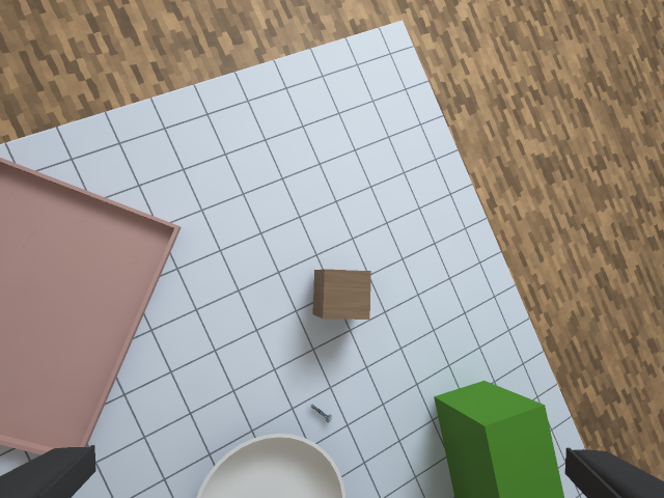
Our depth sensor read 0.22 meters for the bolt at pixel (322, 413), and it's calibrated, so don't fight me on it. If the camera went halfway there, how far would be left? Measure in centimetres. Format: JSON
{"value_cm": 11}
